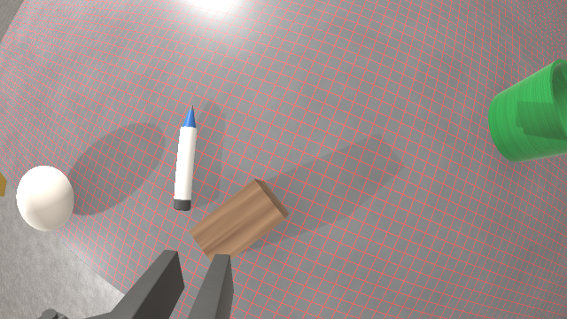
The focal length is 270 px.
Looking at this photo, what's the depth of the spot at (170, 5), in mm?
The camera is 245 millimetres from the spot at (170, 5).

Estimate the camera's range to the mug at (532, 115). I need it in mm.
Maybe 143 millimetres.

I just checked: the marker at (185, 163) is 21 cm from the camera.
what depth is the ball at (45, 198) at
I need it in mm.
The camera is 178 millimetres from the ball at (45, 198).

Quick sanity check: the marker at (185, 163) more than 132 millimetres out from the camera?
Yes.

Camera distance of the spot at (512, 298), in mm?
The camera is 182 millimetres from the spot at (512, 298).

